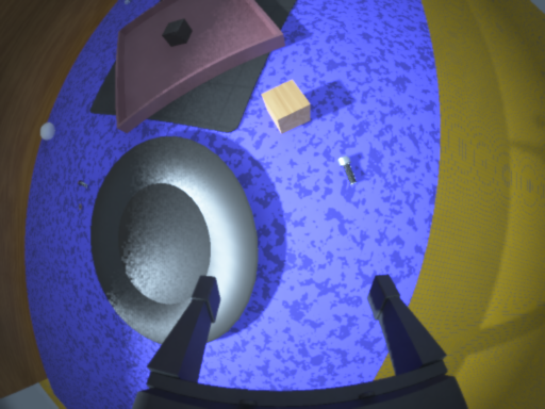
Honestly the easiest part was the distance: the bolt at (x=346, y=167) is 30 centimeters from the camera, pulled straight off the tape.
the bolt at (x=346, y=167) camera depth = 30 centimeters
